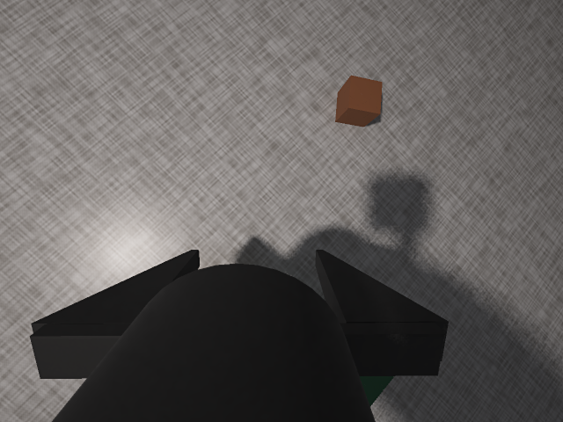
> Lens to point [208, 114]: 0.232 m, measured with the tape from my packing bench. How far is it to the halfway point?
0.116 m
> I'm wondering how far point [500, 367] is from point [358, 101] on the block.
0.29 m
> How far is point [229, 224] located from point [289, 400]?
0.199 m
